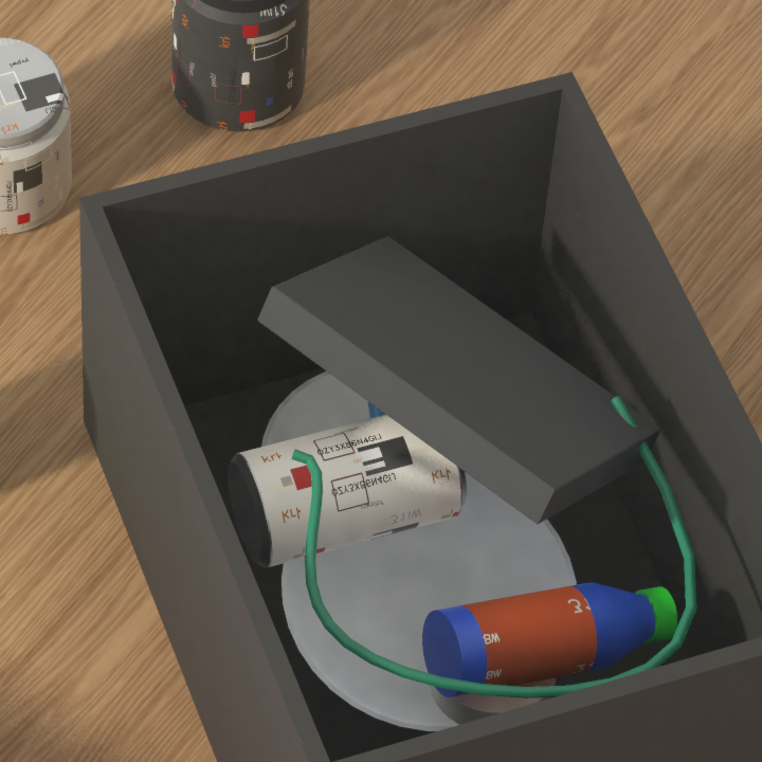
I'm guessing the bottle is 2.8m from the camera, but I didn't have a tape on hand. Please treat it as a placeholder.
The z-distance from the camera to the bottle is 2.13m.
